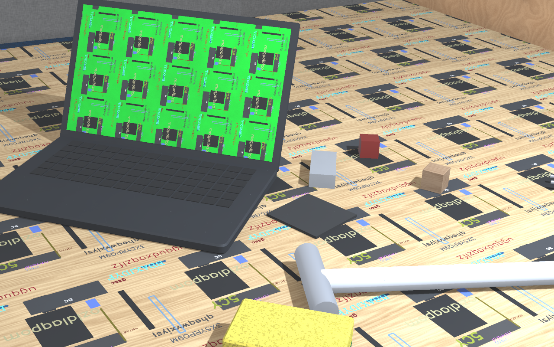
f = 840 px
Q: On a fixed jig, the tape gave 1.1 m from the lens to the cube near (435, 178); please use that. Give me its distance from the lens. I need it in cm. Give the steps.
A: Depth = 110.0 cm (as stated)
No estimate is needed, so the answer is 110.0 cm.
